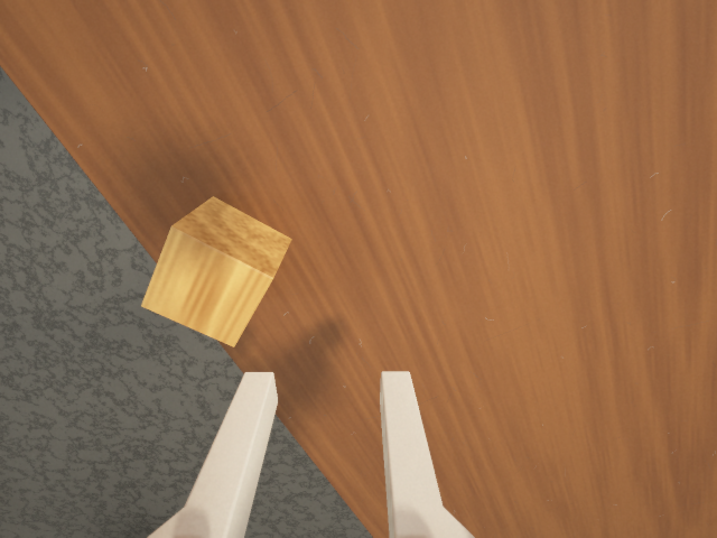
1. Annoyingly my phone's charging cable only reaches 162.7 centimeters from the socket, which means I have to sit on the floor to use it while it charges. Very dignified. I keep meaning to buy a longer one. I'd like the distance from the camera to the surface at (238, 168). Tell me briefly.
Approximately 14 centimeters.
